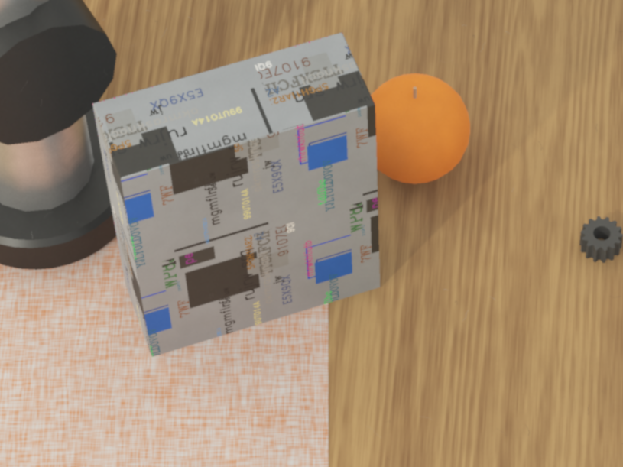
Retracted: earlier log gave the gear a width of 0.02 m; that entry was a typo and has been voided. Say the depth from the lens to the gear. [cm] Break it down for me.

True size ≈ 3.0 cm
Edge pixels: (580, 237), (622, 241)
Size in the image = √((622 - 580)² + (241 - 237)²) = 42 px
Focal length ≈ 2430 px
Depth = focal length × true size / size in the image = 2430 × 3.0 / 42 = 173.6 cm
